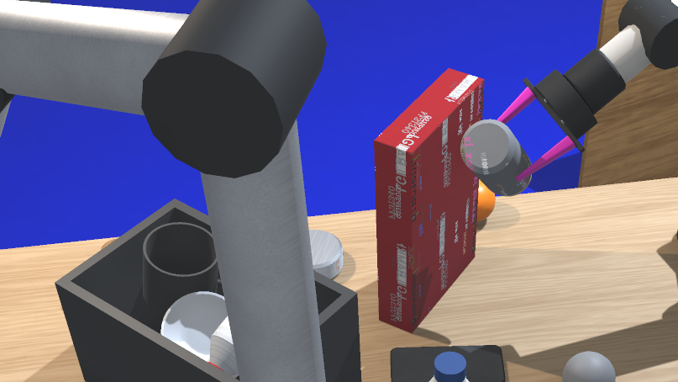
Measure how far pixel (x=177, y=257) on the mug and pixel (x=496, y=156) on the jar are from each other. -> approximately 0.42 metres
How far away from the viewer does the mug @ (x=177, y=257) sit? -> approximately 1.42 metres
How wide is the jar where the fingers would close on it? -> approximately 0.06 metres
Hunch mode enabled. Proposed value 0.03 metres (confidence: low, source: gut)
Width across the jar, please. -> approximately 0.06 metres
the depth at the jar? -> approximately 1.3 metres
